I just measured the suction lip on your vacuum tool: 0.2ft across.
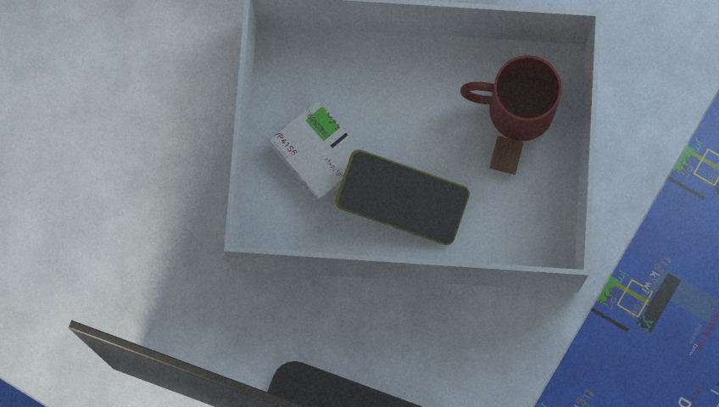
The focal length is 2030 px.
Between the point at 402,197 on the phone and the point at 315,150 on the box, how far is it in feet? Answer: 0.4ft
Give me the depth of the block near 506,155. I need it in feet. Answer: 7.7ft
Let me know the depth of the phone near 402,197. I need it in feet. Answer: 7.6ft
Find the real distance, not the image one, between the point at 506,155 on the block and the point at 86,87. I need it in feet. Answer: 1.6ft
